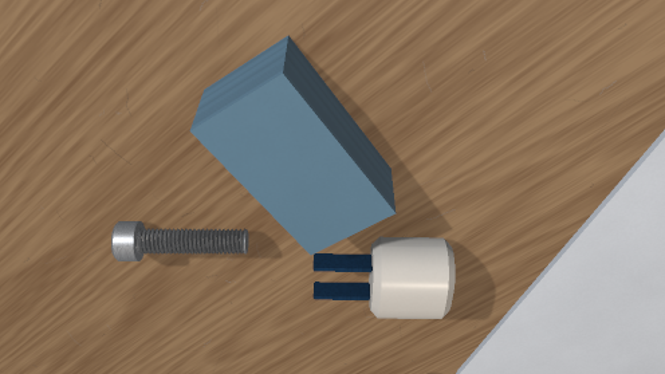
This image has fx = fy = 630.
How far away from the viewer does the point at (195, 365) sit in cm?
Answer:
approx. 24.3 cm
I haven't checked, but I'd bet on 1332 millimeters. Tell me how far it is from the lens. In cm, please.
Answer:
approx. 24.3 cm
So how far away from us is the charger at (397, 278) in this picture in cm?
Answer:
approx. 18.5 cm
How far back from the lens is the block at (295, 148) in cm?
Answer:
approx. 15.5 cm
